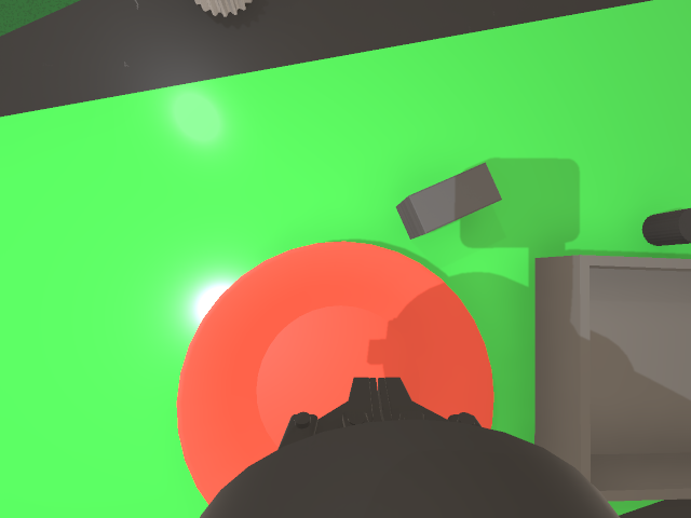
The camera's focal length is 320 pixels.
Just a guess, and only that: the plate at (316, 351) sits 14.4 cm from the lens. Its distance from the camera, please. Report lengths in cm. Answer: 20.4
